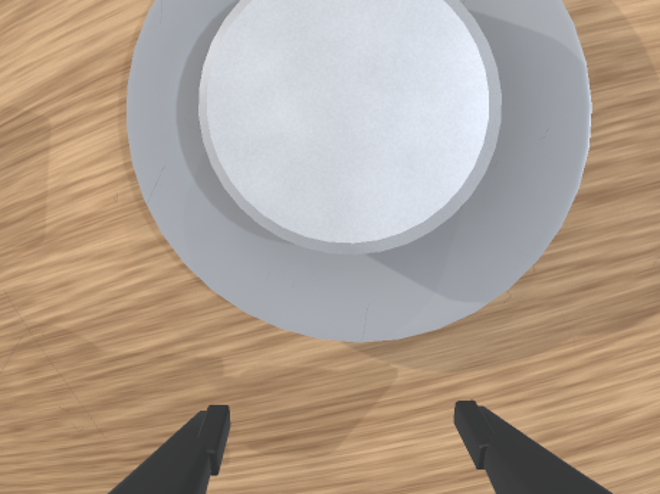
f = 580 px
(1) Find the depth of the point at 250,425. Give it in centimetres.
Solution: 21.8cm
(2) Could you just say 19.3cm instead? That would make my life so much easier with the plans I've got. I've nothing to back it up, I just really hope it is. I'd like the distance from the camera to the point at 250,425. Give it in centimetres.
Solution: 21.8cm
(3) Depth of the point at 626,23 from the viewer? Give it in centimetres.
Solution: 17.2cm
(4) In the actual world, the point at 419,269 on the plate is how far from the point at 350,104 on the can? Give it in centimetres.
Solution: 6.2cm
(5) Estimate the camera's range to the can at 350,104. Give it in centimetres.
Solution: 15.2cm
